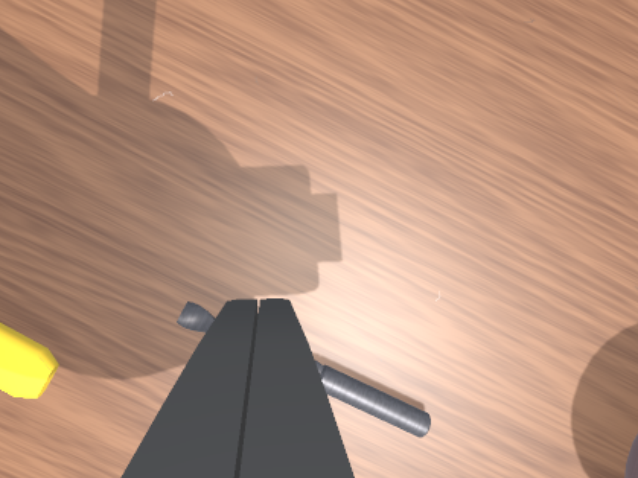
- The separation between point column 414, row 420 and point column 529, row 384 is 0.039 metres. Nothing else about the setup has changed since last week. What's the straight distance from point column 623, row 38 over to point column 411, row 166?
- 0.073 metres
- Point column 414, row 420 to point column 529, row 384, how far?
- 0.039 metres
